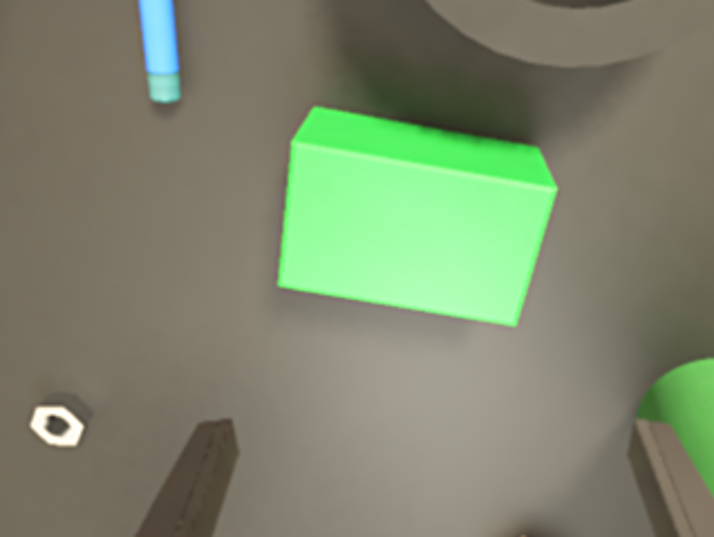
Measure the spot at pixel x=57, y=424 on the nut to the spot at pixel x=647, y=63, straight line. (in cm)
approx 27.5 centimeters
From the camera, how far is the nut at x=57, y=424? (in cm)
About 29.7 centimeters from the camera.
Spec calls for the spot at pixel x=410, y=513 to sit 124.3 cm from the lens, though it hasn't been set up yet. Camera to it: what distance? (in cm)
Depth: 30.7 centimeters.
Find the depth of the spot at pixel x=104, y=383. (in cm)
Somewhere near 28.8 centimeters.
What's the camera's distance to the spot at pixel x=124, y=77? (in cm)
About 22.5 centimeters from the camera.
